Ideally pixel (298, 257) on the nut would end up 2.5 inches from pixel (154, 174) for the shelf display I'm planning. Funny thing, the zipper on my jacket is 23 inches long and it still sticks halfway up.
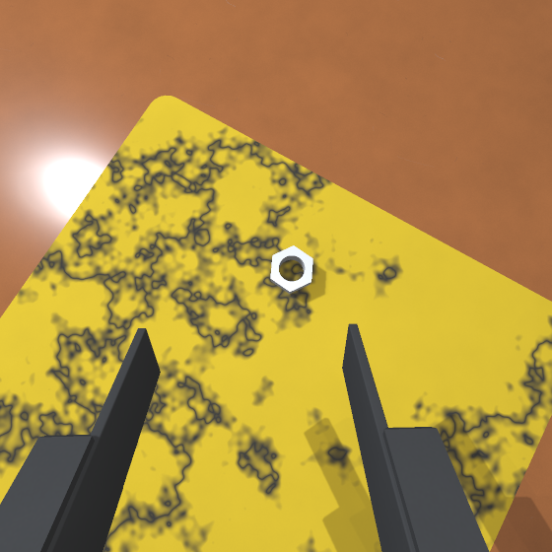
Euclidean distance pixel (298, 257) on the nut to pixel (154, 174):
4.6 inches.
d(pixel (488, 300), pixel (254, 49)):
9.5 inches.
